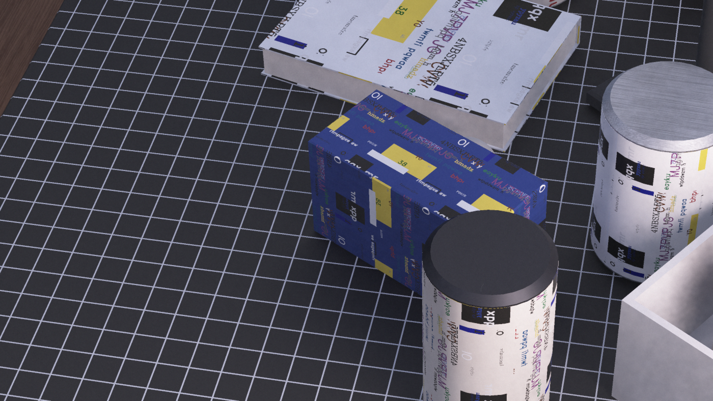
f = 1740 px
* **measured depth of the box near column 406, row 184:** 37.4 inches
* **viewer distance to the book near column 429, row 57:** 43.6 inches
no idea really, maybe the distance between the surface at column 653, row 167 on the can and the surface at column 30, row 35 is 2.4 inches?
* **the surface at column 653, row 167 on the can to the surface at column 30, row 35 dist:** 68.9 inches
